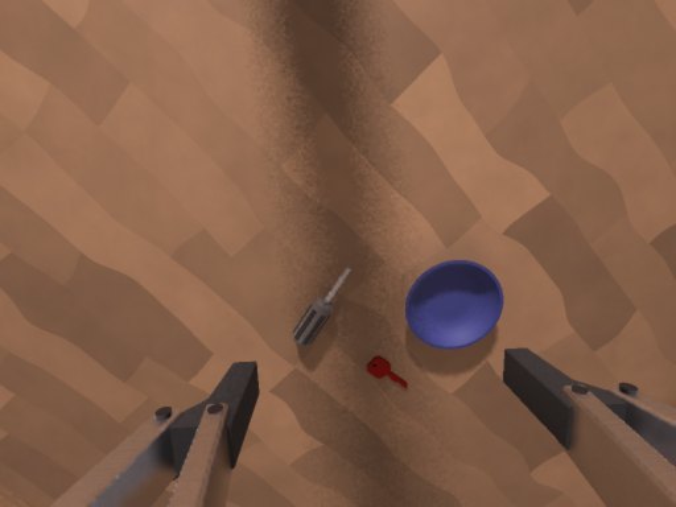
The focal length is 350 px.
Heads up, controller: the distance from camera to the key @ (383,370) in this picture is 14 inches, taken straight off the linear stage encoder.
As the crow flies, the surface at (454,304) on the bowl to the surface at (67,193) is 14.4 inches.
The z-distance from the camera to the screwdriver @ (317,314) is 12.6 inches.
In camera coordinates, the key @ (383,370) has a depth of 14 inches.
